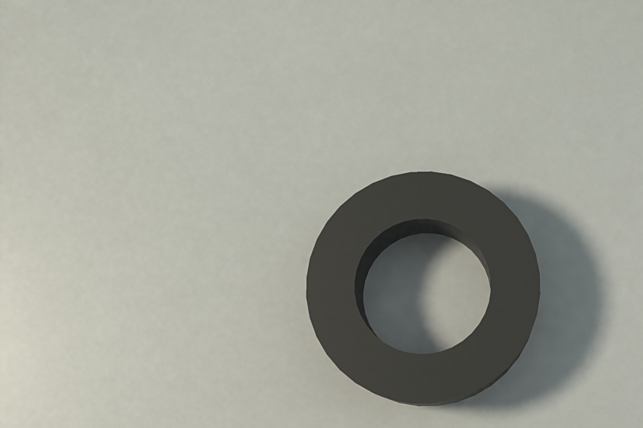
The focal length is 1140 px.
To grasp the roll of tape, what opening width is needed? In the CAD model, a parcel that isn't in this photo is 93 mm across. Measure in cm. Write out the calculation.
Depth ≈ 26.7 cm
Edges: (312, 251), (533, 324)
Size in pixels = √((533 − 312)² + (324 − 251)²) = 233 px
True size = depth × size in pixels ÷ focal length = 26.7 × 233 ÷ 1140 = 5.5 cm
